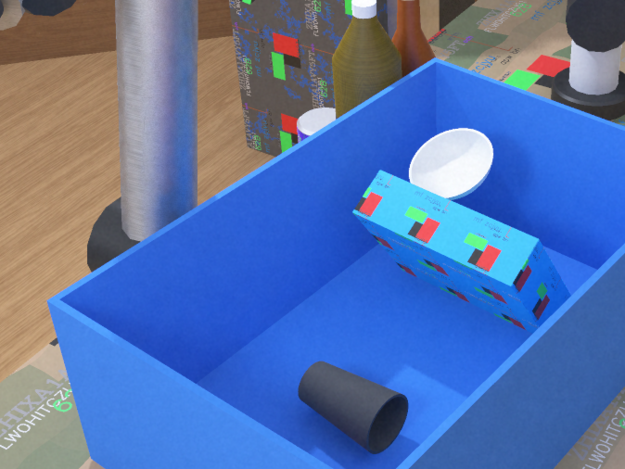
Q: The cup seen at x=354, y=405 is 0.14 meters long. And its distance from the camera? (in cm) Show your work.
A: True span ≈ 14.0 cm (from the question)
Edges: (309, 366), (399, 432)
Span in the image = √((399 − 309)² + (432 − 366)²) = 112 px
Focal length ≈ 1110 px
Depth = focal length × true span ÷ span in the image = 1110 × 14.0 ÷ 112 = 138.8 cm
